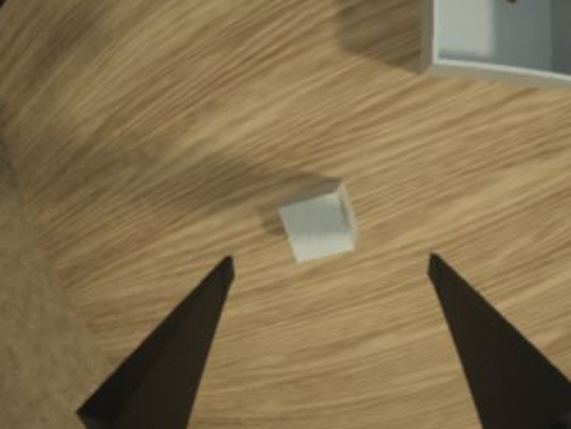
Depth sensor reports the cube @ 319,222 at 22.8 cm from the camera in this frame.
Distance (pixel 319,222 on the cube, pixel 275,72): 11.5 cm.
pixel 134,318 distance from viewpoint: 36.9 cm.
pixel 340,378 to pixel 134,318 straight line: 23.2 cm.
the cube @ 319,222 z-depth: 22.8 cm.
